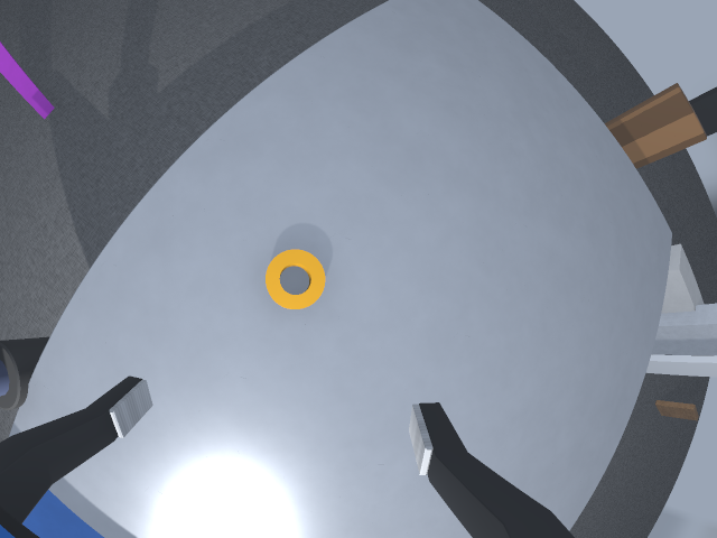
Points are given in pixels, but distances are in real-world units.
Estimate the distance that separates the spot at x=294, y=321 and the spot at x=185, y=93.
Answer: 48.4 in
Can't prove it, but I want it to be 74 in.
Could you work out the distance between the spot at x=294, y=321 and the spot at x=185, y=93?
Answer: 48.4 in
